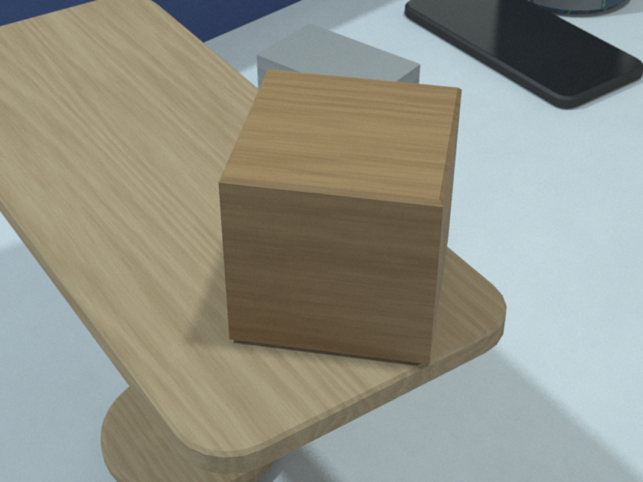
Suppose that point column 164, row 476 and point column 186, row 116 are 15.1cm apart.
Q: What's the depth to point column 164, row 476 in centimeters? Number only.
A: 46.7
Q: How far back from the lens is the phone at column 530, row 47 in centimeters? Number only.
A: 75.2
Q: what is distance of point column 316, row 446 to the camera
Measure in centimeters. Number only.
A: 49.2
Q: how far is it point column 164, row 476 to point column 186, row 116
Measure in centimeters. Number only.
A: 15.1
